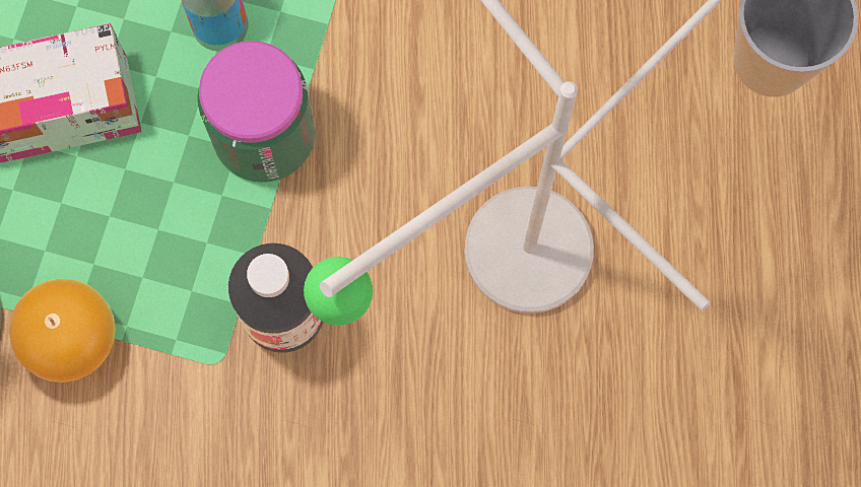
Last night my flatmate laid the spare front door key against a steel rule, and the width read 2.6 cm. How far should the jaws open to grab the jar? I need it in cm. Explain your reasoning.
Depth ≈ 131.9 cm
Edges: (204, 124), (309, 98)
Size in the image = √((309 − 204)² + (124 − 98)²) = 108 px
Focal length ≈ 1710 px
Real size = depth × size in the image / focal length = 131.9 × 108 / 1710 = 8.3 cm
